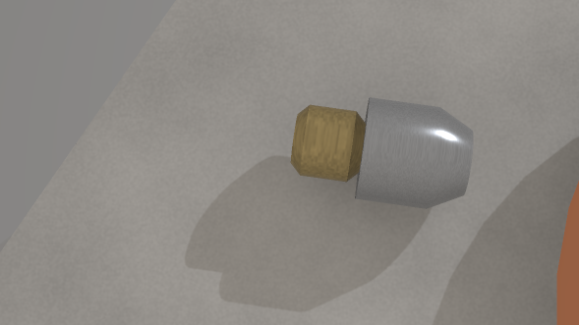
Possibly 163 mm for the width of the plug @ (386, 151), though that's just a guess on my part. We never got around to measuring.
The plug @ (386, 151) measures 20 mm across.
